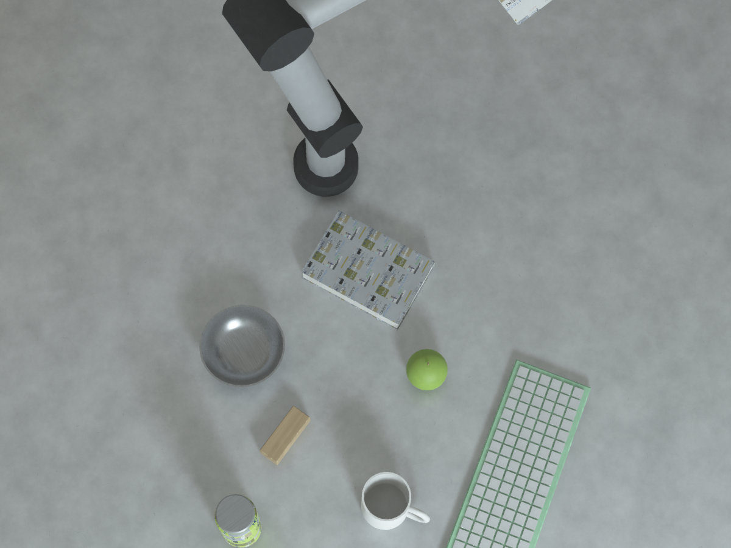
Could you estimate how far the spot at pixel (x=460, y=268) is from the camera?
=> 2.37 metres
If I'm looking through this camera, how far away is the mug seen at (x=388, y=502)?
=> 2.23 metres
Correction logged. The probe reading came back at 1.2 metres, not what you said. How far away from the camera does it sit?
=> 1.2 metres
